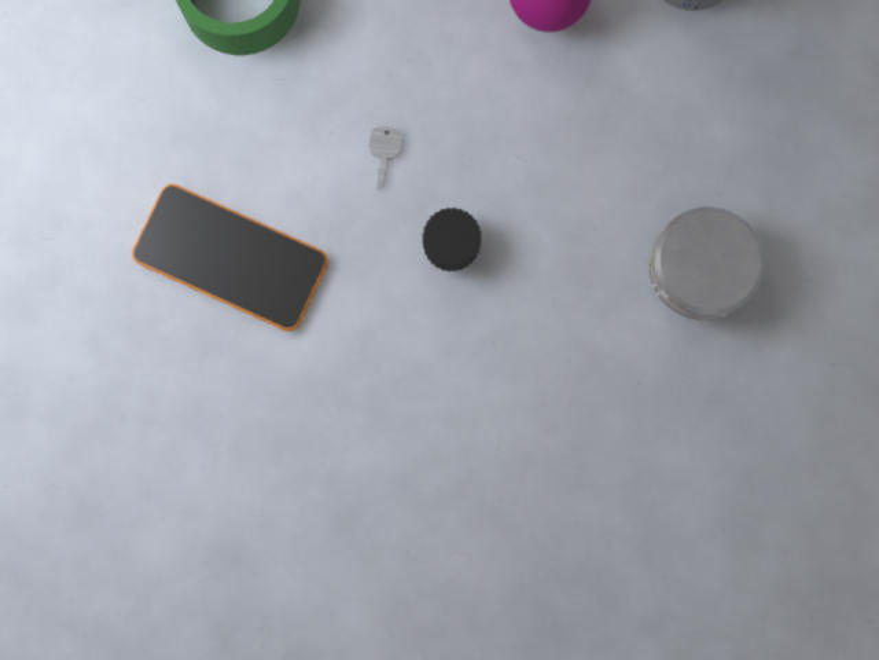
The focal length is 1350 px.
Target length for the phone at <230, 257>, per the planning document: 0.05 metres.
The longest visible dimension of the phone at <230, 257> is 0.144 metres.
